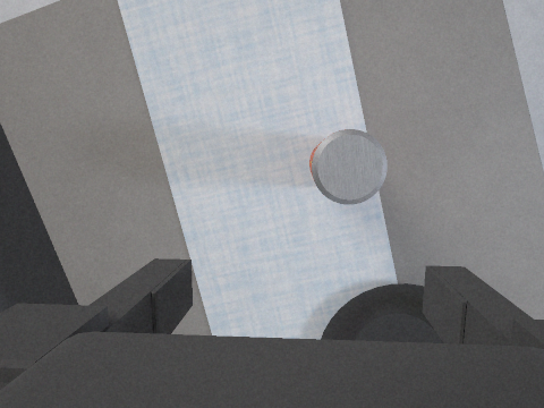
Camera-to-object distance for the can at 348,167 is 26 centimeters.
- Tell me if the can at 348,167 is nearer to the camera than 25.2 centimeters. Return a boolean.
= False
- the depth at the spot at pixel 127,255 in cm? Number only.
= 44.7
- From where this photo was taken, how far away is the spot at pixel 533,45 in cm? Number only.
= 116.3
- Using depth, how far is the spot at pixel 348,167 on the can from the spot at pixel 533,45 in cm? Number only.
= 135.4
